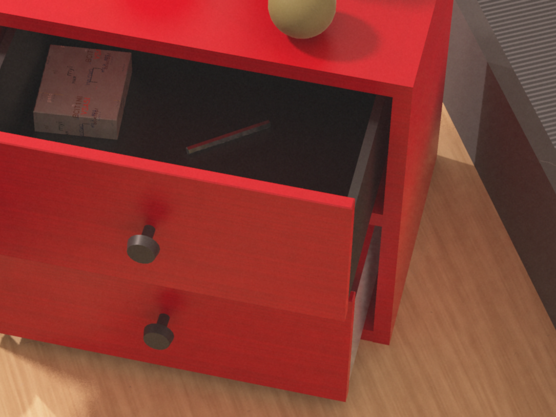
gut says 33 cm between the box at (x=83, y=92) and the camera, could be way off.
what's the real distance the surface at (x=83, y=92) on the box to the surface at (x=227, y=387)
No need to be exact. 30 cm.
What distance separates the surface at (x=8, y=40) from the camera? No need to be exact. 209 cm.
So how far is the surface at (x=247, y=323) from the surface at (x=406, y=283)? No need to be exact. 23 cm.
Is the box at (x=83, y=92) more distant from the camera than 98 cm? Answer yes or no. Yes.
